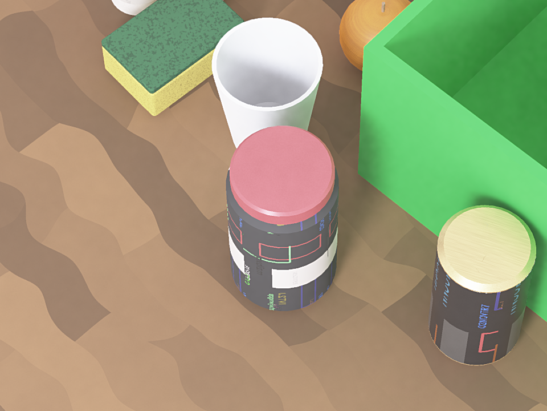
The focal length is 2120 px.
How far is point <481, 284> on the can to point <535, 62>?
About 0.28 m
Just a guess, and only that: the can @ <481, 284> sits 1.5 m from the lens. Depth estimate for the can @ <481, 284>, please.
About 1.4 m
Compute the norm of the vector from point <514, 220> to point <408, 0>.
About 0.3 m
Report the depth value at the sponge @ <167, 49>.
About 1.59 m
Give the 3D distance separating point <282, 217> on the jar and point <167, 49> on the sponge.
About 0.24 m
